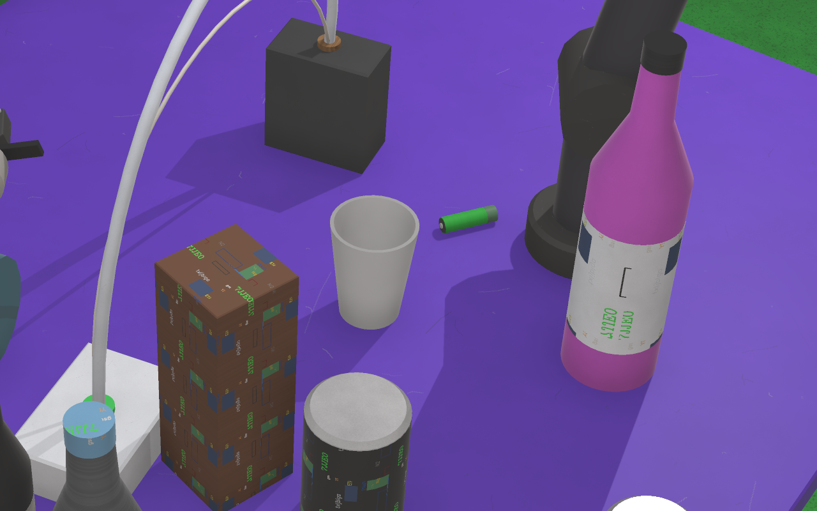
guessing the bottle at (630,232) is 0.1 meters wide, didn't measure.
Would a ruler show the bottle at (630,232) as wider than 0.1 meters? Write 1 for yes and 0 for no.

0

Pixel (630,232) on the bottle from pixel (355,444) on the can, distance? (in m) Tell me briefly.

That's roughly 0.26 meters.

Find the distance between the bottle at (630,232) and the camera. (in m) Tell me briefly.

I'd say 1.36 meters.

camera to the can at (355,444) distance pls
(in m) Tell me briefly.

1.26 meters.

